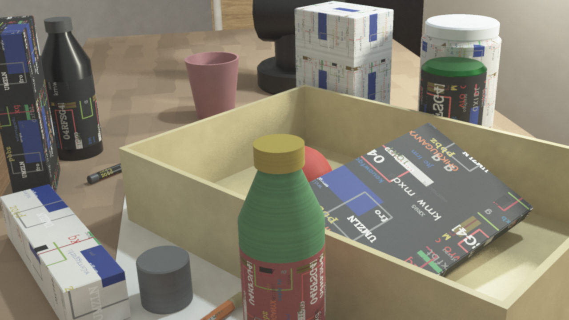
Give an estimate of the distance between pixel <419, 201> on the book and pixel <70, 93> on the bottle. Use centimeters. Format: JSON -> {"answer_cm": 42.5}
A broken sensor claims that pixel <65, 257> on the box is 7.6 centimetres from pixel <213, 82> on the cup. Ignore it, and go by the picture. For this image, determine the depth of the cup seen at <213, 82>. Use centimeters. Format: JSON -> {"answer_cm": 86.8}
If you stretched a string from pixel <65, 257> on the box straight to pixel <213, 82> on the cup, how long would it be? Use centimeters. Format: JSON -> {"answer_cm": 41.9}
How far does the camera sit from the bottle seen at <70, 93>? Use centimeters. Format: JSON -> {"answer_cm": 75.1}
